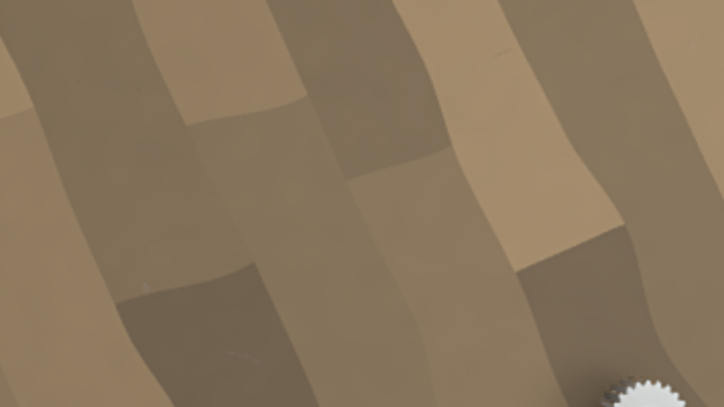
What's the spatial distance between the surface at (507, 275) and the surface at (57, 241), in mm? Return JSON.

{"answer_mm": 162}

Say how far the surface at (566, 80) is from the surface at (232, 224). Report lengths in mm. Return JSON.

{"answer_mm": 137}

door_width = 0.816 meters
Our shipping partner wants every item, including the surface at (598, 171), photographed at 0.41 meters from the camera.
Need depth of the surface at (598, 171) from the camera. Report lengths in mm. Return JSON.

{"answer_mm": 289}

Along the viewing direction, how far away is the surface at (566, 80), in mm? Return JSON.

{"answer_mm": 292}

